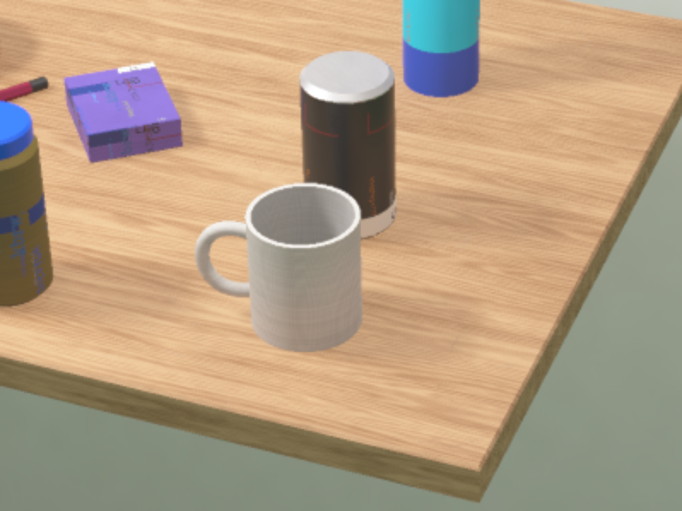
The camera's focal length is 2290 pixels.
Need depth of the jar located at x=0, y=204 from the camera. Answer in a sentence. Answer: The jar located at x=0, y=204 has a depth from the camera of 152 centimeters.
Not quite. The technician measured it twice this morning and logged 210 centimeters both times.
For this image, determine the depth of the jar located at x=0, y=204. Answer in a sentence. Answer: Along the camera's viewing axis, the jar located at x=0, y=204 is 210 centimeters out.
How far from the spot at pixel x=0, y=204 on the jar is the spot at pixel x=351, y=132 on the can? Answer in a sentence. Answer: Between the spot at pixel x=351, y=132 on the can and the spot at pixel x=0, y=204 on the jar, the distance is 34 centimeters.
